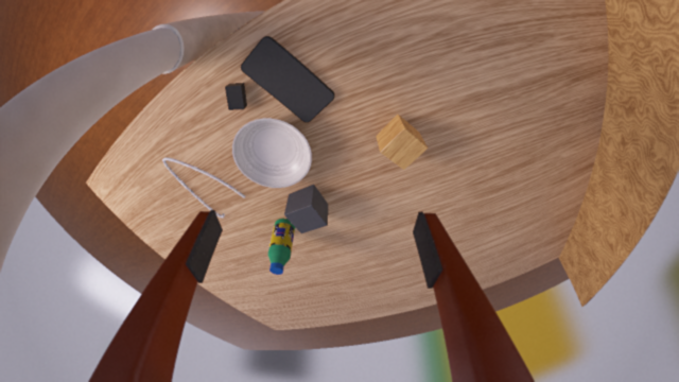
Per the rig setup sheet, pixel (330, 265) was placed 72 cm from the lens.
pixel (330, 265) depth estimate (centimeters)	72
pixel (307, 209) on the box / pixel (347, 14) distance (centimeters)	34.9
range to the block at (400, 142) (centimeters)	38.7
